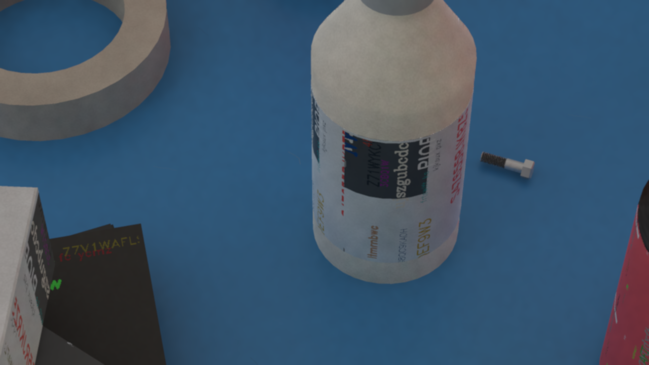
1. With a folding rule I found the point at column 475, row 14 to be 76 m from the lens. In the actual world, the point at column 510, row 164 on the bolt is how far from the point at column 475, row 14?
10.1 cm.
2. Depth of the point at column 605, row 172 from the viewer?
69.2 cm.
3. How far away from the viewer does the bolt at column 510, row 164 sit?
68.8 cm.
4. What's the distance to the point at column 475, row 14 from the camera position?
I think there's been a mix-up: it looks like 75.6 cm, not 76 m.
